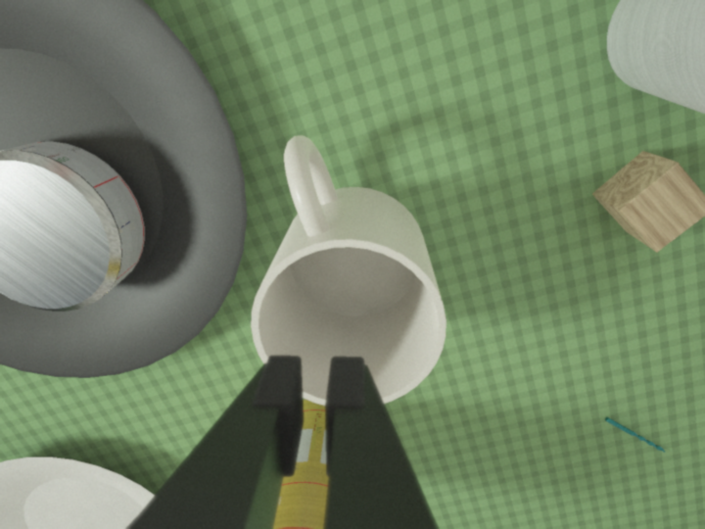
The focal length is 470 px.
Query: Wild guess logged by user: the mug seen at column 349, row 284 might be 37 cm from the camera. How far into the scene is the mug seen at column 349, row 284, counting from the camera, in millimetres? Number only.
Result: 274
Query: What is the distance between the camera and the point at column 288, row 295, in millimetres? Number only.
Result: 254
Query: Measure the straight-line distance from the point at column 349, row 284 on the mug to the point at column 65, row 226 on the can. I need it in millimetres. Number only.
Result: 148
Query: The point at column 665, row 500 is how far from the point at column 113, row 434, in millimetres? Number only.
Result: 394
